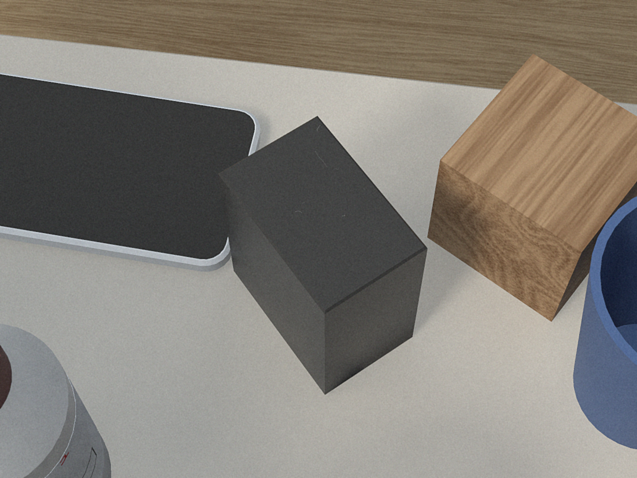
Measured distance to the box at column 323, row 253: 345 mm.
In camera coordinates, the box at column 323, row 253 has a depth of 345 mm.
